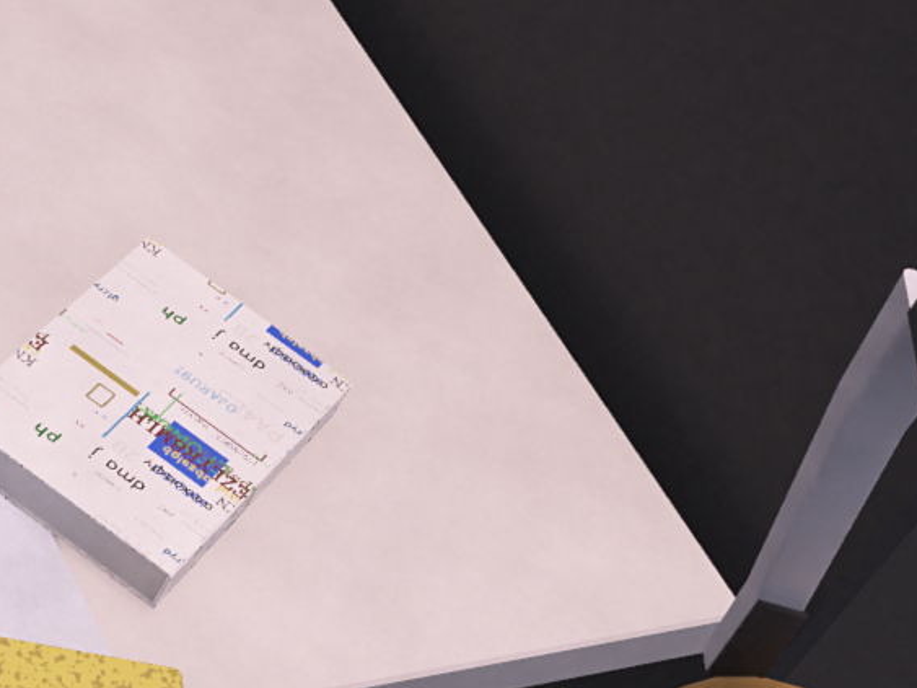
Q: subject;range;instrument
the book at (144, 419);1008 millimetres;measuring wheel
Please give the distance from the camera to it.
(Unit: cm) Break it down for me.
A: Distance from the camera ≈ 100.8 cm (as stated)
No estimate is needed, so the answer is 100.8 cm.
